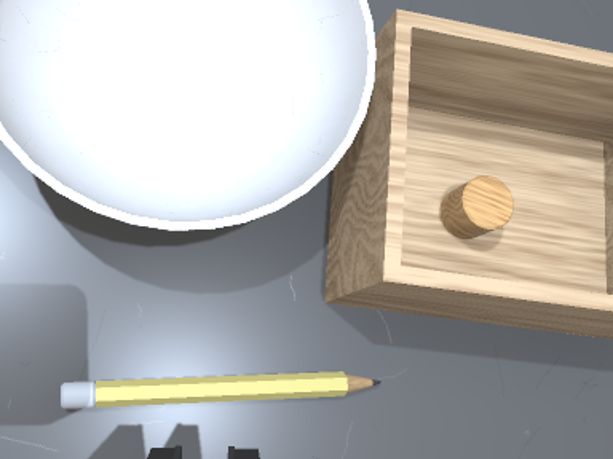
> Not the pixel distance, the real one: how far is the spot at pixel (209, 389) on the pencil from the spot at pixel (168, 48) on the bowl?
14.7 centimeters
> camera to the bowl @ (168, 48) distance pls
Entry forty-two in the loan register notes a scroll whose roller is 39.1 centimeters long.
27 centimeters
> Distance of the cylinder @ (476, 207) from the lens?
27.3 centimeters
